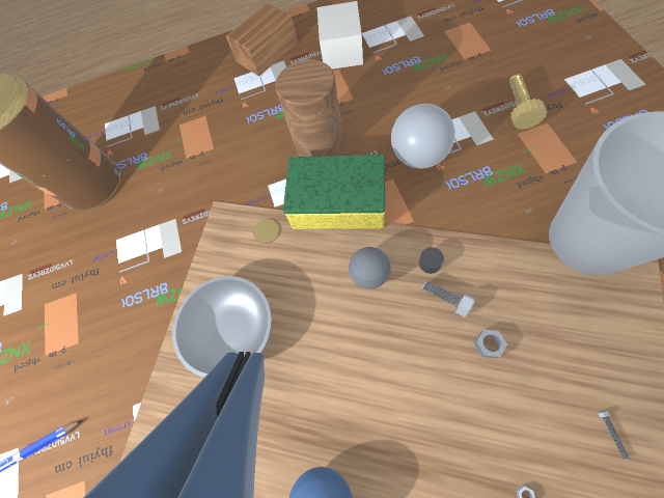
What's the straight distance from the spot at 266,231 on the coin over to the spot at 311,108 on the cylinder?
roughly 118 mm

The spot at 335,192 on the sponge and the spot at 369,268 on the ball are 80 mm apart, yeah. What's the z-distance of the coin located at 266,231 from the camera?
roughly 377 mm

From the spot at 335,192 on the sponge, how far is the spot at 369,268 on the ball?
80 mm

